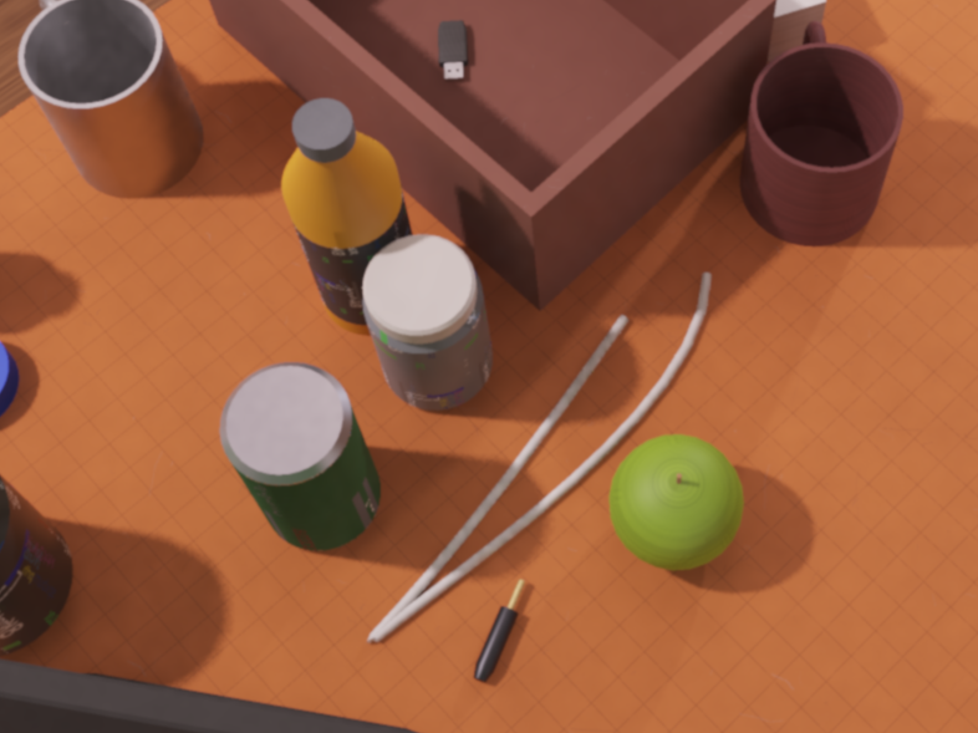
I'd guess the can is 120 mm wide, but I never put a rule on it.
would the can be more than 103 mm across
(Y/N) N
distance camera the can about 789 mm
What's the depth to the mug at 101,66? about 991 mm
